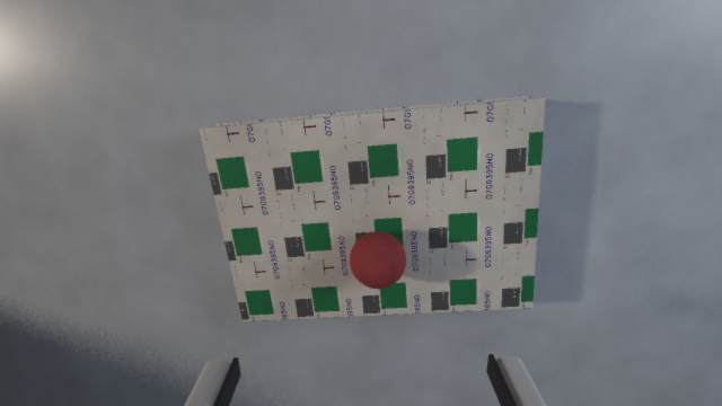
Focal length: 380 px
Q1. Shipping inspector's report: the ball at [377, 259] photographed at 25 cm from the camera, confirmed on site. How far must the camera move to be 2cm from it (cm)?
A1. 23cm.

